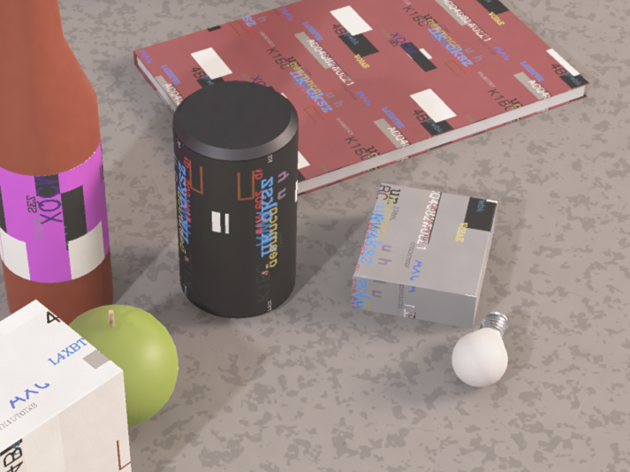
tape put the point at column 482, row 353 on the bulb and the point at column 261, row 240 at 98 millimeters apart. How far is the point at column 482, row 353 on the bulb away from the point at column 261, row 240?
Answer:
98 millimeters
